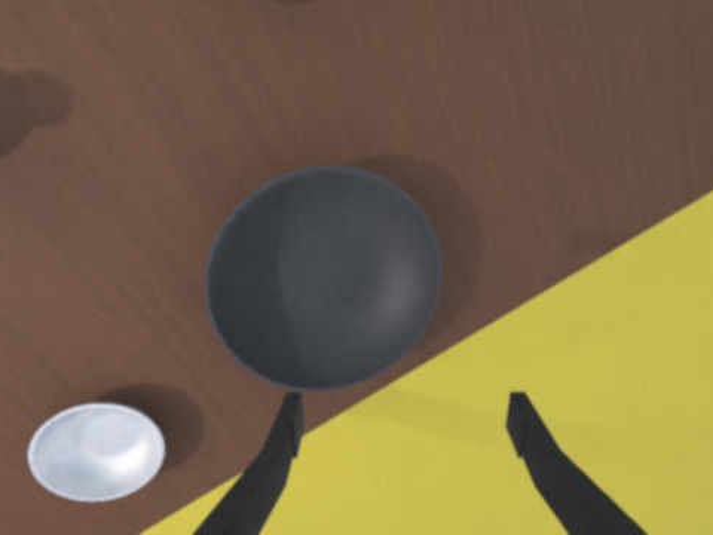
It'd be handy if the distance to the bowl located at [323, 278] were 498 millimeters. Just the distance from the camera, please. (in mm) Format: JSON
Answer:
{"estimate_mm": 369}
